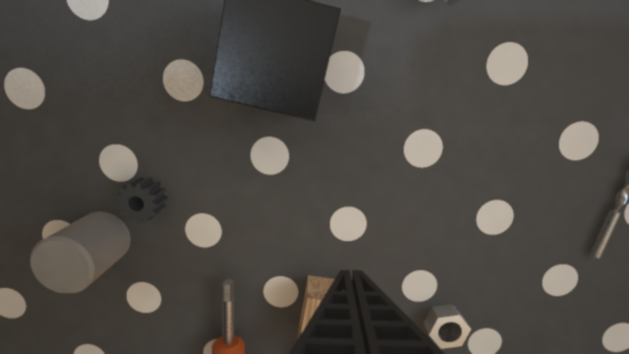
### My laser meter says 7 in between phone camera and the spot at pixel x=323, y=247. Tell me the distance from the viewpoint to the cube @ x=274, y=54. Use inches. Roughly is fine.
approximately 5 in

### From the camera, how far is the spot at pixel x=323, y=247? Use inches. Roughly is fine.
7 in

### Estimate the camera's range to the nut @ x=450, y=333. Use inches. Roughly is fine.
approximately 7 in

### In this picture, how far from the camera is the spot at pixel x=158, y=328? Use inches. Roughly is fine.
approximately 7 in

